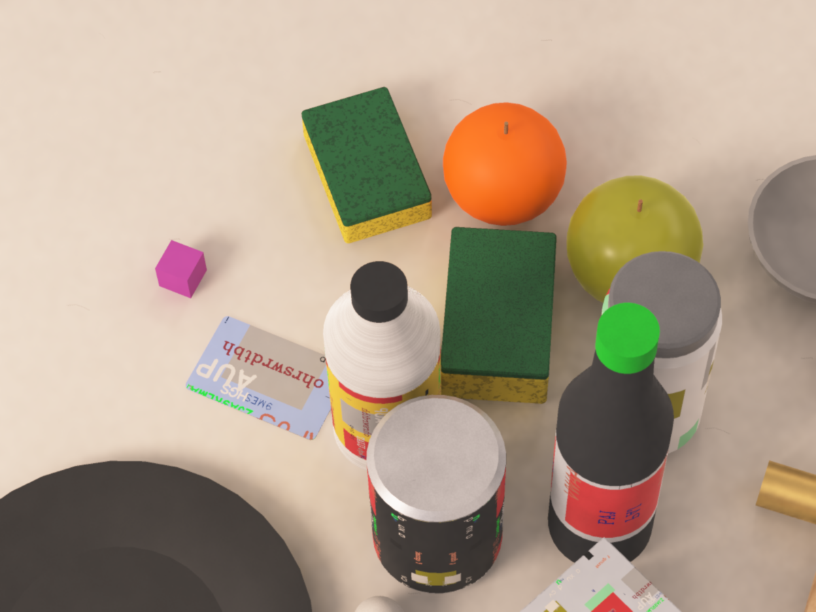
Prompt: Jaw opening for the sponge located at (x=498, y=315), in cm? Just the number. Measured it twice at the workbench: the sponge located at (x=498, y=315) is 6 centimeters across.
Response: 6

